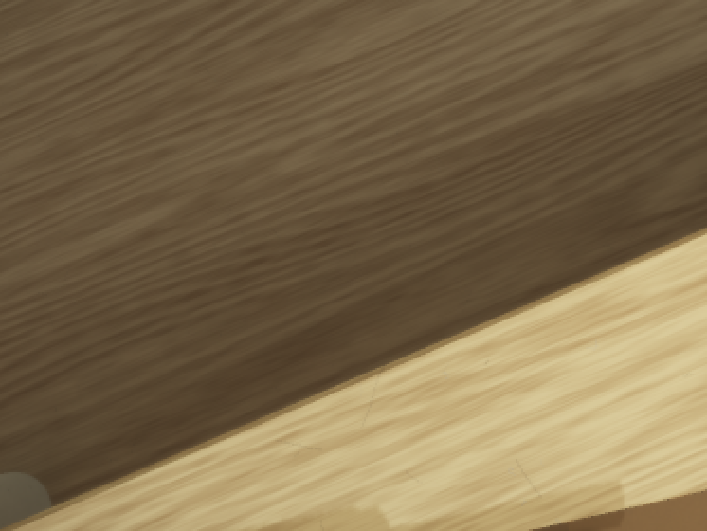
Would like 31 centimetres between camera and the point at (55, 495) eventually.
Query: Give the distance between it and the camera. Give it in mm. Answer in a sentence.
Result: The camera is separated from the point at (55, 495) by 1002 mm.
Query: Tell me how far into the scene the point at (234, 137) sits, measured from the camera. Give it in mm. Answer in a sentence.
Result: The camera sees the point at (234, 137) at a depth of 1031 mm.
